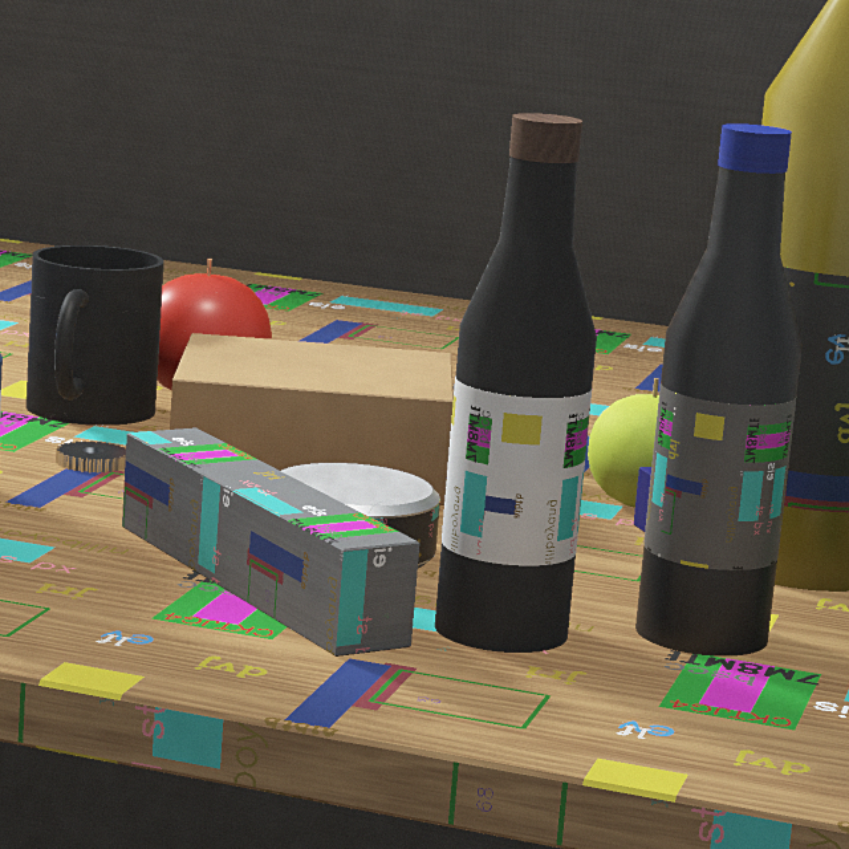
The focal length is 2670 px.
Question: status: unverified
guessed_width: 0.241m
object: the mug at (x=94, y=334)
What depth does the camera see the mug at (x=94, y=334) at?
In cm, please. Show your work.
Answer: True size ≈ 7.3 cm
Edge pixels: (30, 332), (158, 338)
Size in the image = √((158 - 30)² + (338 - 332)²) = 128 px
Distance from the camera = focal length · true size / size in the image = 2670 · 7.3 / 128 = 152.3 cm
